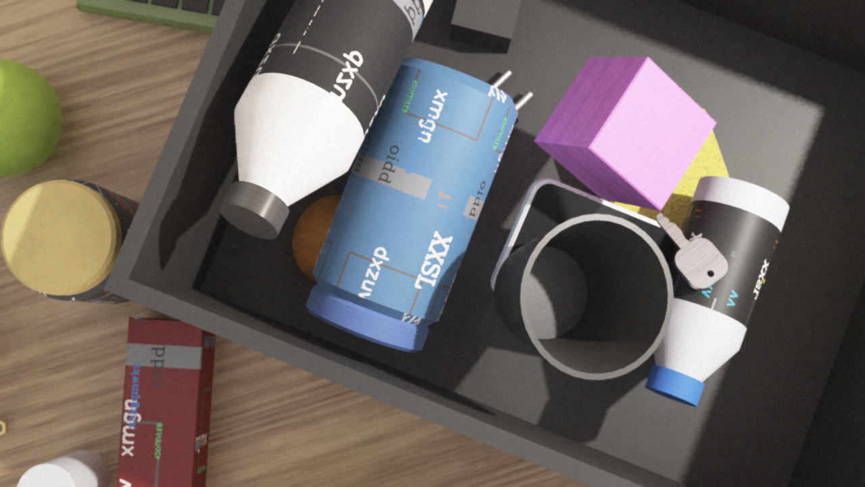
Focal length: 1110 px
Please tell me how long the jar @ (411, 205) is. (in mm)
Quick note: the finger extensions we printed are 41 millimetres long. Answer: Somewhere around 145 millimetres.
